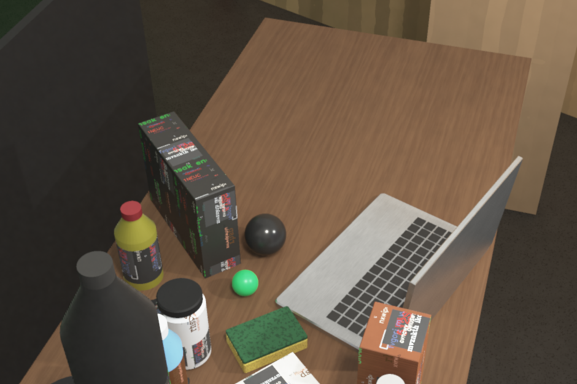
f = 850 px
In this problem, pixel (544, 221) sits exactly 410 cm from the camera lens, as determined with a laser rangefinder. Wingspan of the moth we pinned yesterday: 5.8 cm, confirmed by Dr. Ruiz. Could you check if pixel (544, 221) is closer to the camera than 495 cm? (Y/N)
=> Y
